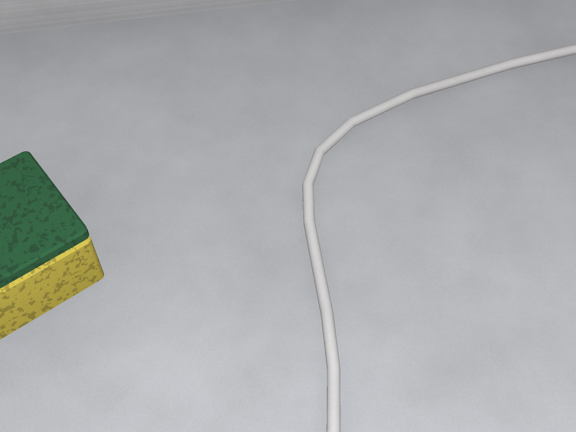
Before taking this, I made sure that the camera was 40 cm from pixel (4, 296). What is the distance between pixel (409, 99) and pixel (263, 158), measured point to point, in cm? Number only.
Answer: 10.7
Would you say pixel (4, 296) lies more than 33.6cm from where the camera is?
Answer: Yes
